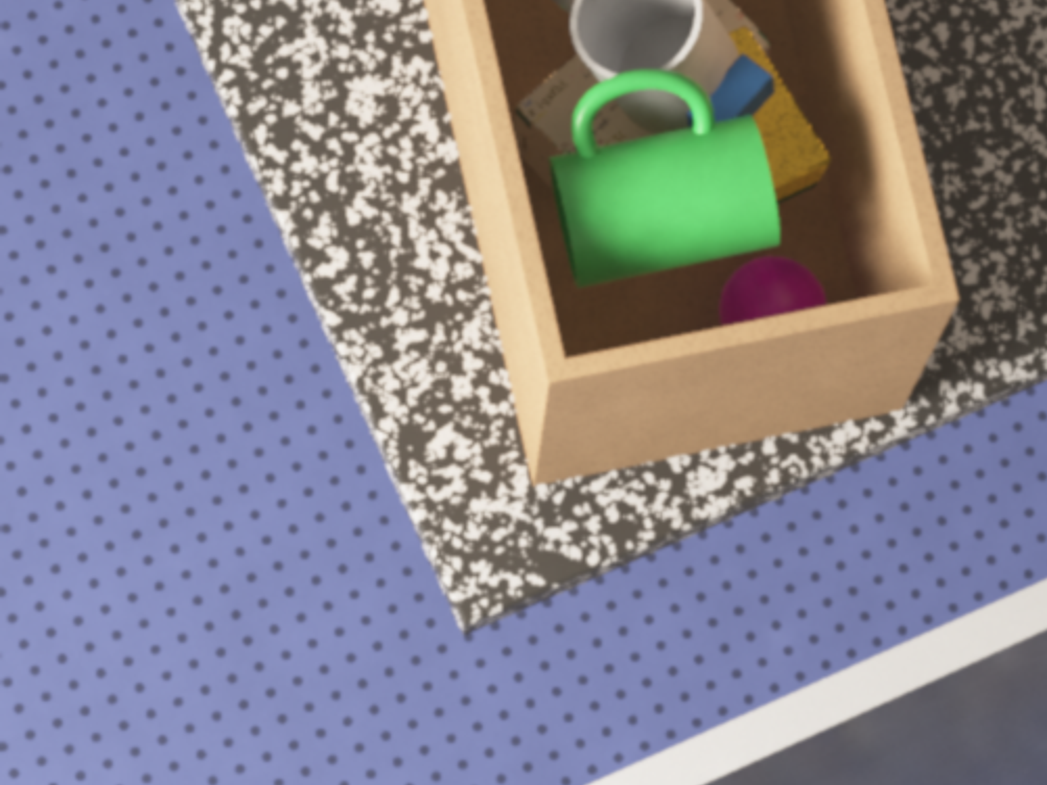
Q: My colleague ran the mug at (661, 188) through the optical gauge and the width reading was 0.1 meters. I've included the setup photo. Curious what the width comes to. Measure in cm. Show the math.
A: Real span = 10.0 cm (as stated)
There's nothing to calculate: the width is 10.0 cm.
